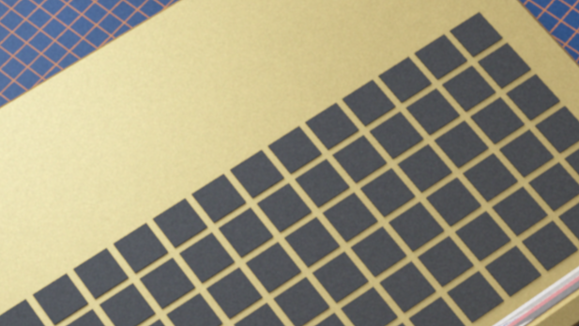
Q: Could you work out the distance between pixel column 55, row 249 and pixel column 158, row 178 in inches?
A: 2 inches.
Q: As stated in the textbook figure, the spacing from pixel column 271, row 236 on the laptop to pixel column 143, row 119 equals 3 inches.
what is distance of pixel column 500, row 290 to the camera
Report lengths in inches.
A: 27.9 inches.
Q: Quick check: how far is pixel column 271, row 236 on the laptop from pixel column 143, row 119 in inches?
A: 3 inches.
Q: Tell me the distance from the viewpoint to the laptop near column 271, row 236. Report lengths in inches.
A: 28.3 inches.
